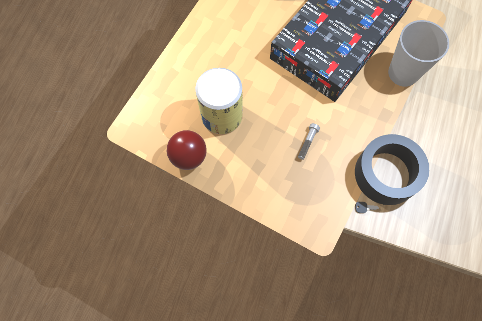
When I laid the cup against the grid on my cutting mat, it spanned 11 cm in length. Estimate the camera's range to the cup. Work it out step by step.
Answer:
True size ≈ 11.0 cm, as given
Edge pixels: (389, 76), (439, 26)
Size in pixels = √((439 − 389)² + (76 − 26)²) = 71 px
Focal length ≈ 460 px
Distance from the camera = focal length × true size ÷ size in pixels = 460 × 11.0 ÷ 71 = 71.3 cm
